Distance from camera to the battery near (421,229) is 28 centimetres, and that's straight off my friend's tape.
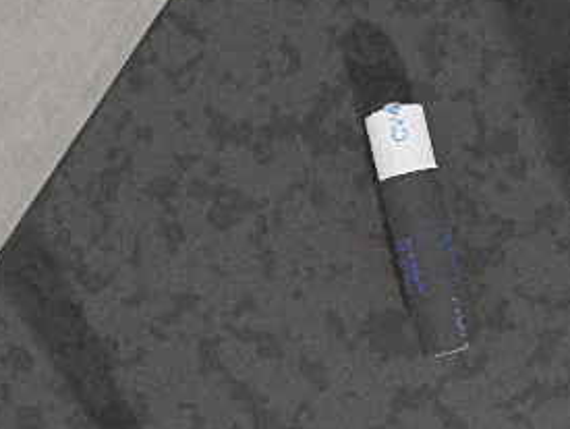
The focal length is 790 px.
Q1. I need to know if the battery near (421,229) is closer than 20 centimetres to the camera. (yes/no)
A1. No

